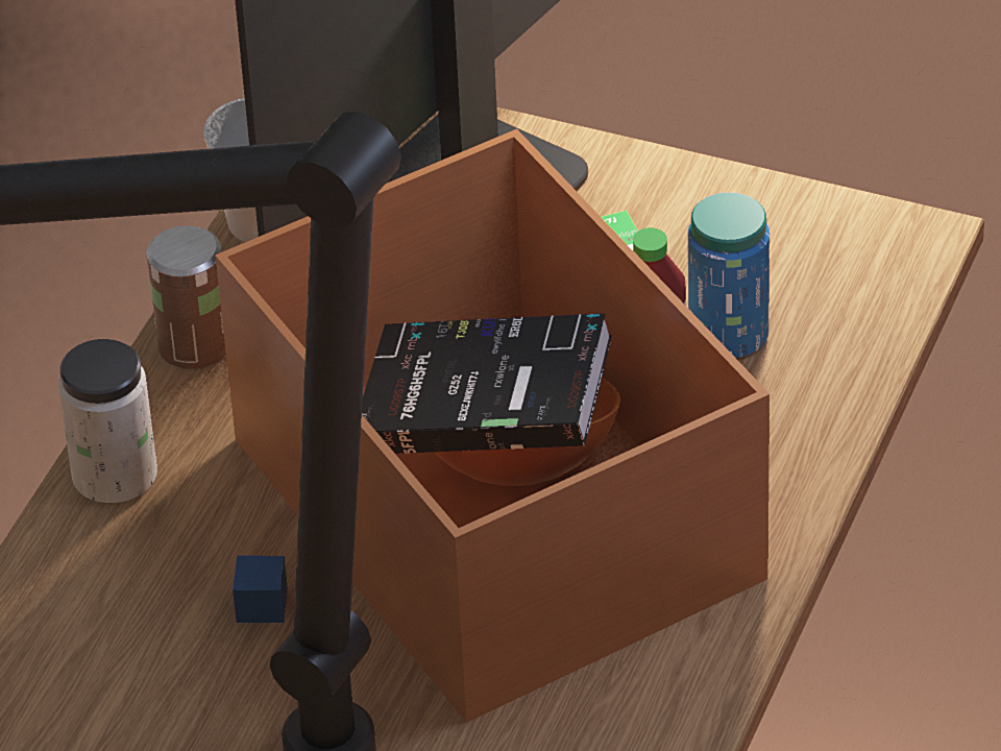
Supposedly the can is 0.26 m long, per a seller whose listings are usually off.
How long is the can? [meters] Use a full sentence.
The longest visible dimension of the can is 0.13 m.
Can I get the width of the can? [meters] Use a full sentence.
The physical width of the can comes out to 0.06 m.
